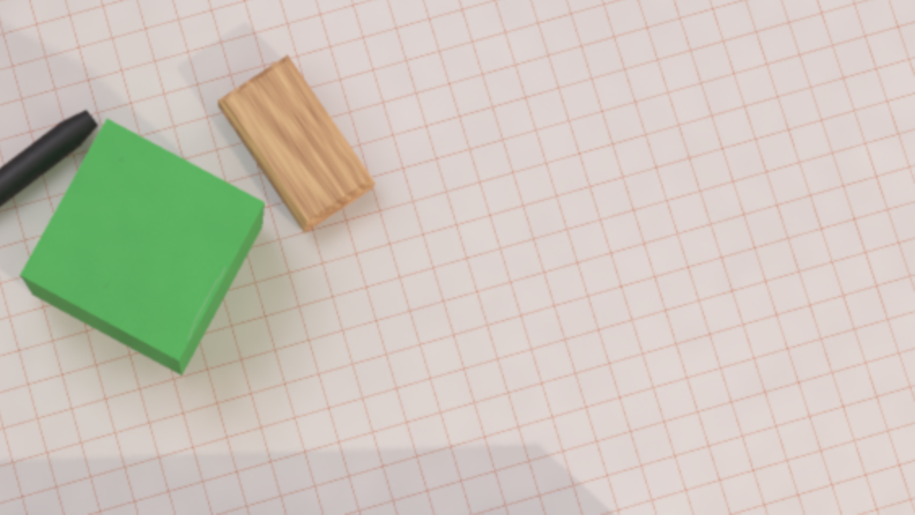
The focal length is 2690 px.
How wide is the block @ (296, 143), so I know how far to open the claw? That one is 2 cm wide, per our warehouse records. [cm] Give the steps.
Actual size = 2.0 cm (your figure)
There's nothing to calculate: the width is 2.0 cm.
